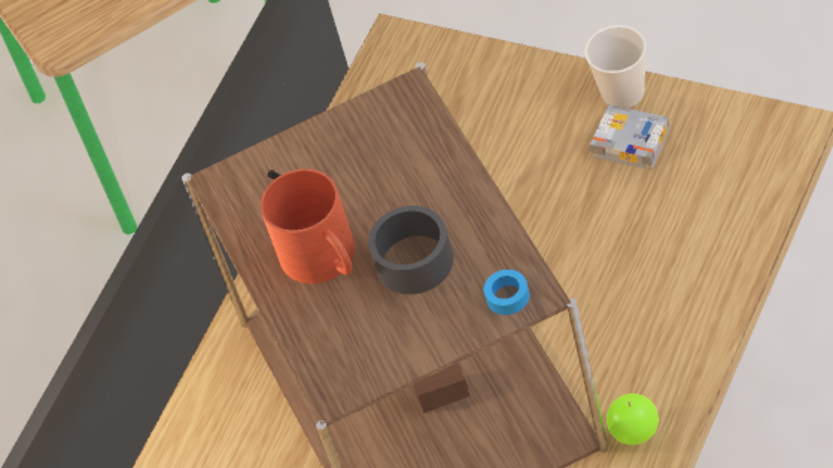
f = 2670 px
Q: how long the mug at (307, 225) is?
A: about 0.13 m
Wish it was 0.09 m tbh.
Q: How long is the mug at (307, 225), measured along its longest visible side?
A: about 0.13 m
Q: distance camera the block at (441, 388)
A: about 3.32 m
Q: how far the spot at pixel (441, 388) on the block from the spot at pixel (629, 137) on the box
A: about 0.45 m
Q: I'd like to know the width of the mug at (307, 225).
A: about 0.09 m
